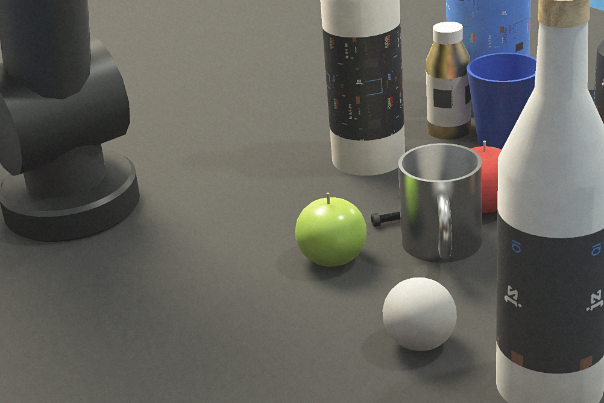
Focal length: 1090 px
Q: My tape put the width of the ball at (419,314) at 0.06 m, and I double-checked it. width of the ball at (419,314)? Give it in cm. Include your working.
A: True size = 6.0 cm (as stated)
There's nothing to calculate: the width is 6.0 cm.
